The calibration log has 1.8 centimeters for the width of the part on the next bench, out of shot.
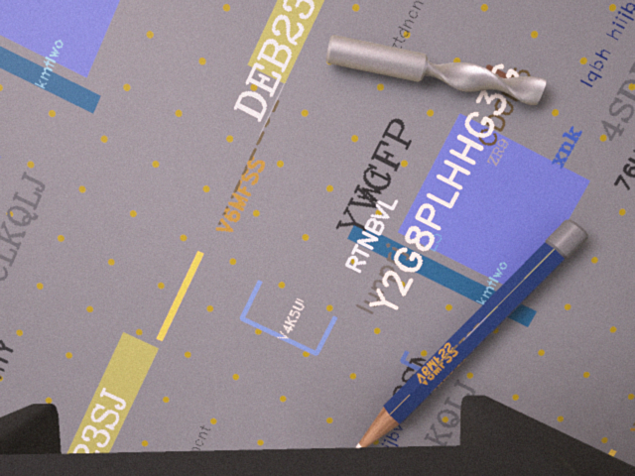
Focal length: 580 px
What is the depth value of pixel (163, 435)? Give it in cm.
22.2 centimeters.
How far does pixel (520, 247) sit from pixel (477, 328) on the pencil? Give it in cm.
3.4 centimeters.
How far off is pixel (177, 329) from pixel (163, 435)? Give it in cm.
4.3 centimeters.
